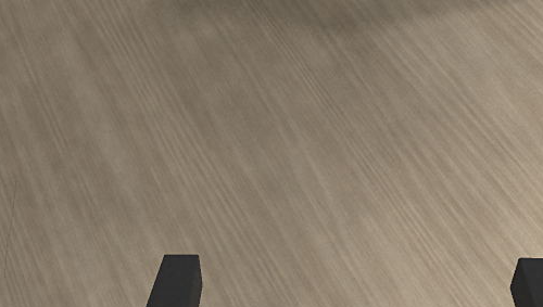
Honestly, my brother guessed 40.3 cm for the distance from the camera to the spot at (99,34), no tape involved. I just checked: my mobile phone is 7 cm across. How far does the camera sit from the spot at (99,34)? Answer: 34.8 cm
